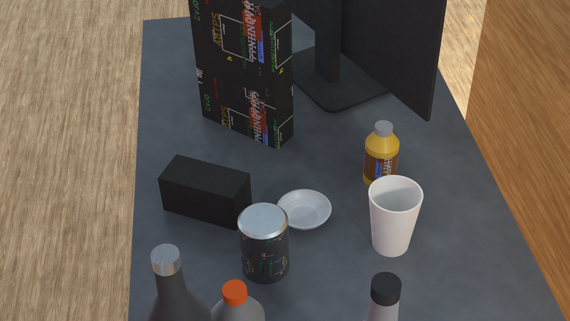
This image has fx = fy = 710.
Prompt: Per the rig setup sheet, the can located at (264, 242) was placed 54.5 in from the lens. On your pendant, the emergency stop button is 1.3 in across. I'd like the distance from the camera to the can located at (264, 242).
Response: 54.5 in

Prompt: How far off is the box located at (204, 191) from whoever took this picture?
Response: Approx. 60.8 in

